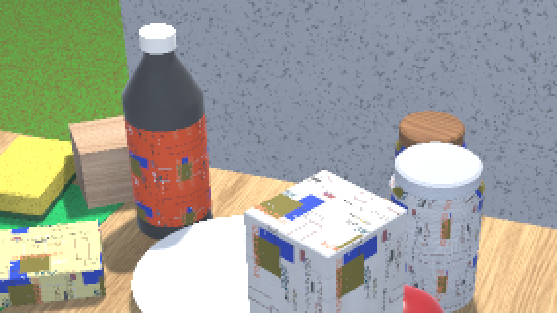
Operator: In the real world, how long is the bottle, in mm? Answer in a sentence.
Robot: The longest visible dimension of the bottle is 181 millimetres.
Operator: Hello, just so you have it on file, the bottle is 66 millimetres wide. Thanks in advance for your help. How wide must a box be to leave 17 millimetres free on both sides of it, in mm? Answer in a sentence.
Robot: Going by the figure you gave, it's 100 millimetres.
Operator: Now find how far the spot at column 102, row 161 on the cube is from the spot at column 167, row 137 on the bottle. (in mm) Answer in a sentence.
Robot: Measured in 3D, the distance from the spot at column 167, row 137 on the bottle to the spot at column 102, row 161 on the cube is 105 millimetres.
